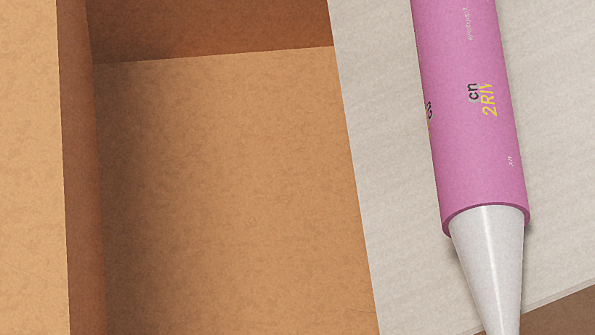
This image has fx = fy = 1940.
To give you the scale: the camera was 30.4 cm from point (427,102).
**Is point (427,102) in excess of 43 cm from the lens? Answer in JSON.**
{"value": false}

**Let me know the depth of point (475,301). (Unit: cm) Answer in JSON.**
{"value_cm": 29}

